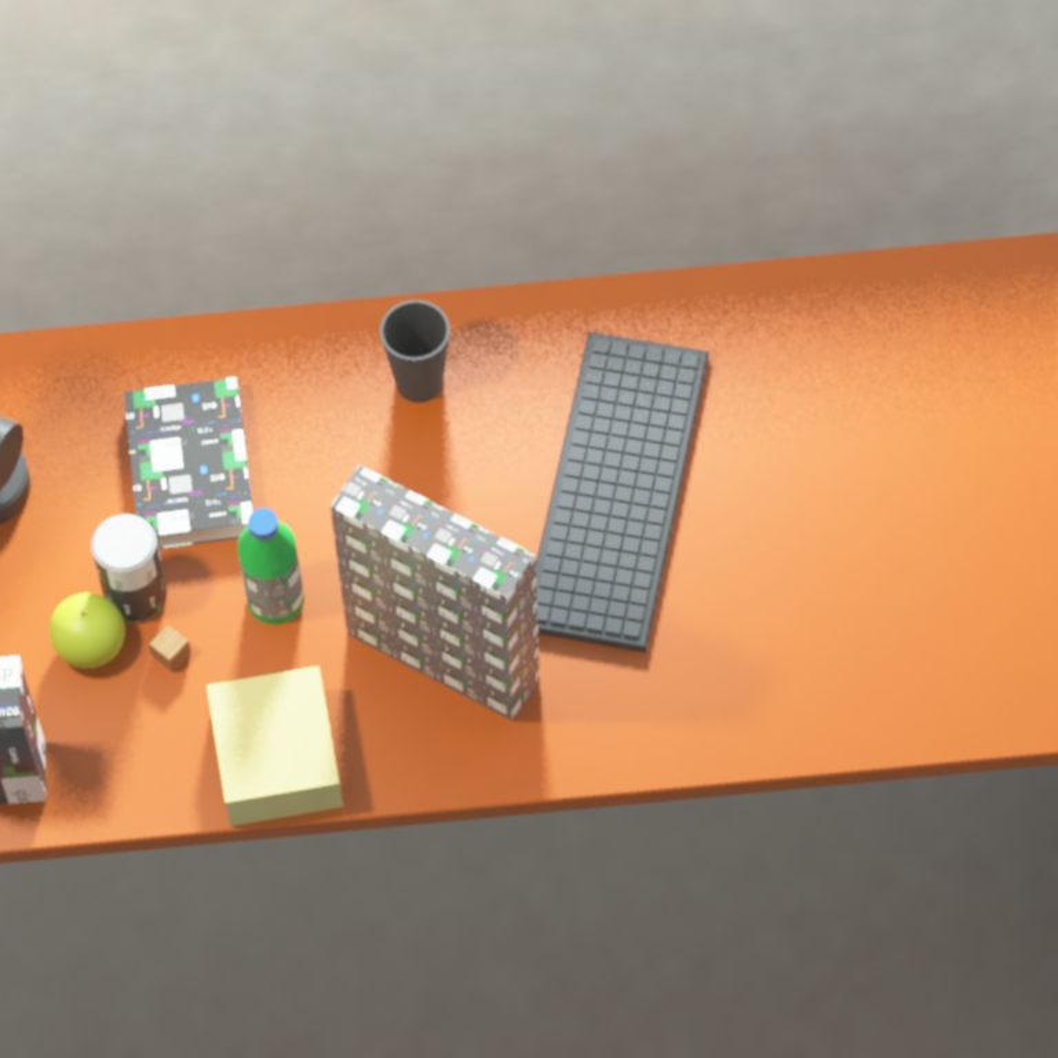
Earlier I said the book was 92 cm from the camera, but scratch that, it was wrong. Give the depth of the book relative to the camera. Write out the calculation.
Physical size ≈ 12.0 cm
Edge pixels: (132, 470), (246, 457)
Size in pixels = √((246 - 132)² + (470 - 457)²) = 115 px
Focal length ≈ 3930 px
Depth = focal length · physical size / size in pixels = 3930 · 12.0 / 115 = 410.1 cm
